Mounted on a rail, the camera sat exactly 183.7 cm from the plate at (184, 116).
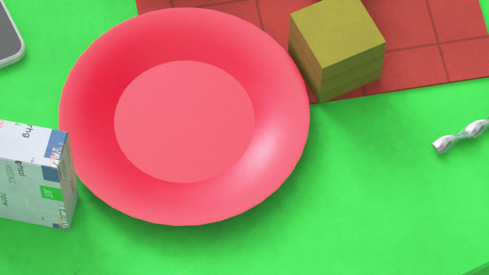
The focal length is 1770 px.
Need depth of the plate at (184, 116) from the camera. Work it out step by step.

Depth = 183.7 cm (from the question)
So the depth is 183.7 cm.
